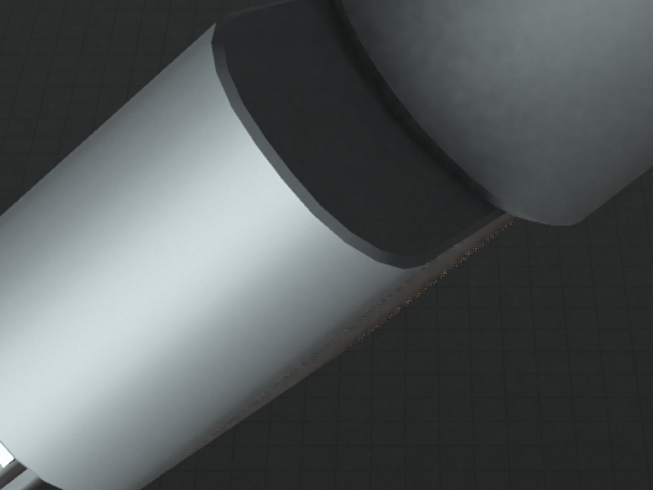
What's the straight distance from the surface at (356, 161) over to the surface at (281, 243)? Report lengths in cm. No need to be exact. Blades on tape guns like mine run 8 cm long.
2
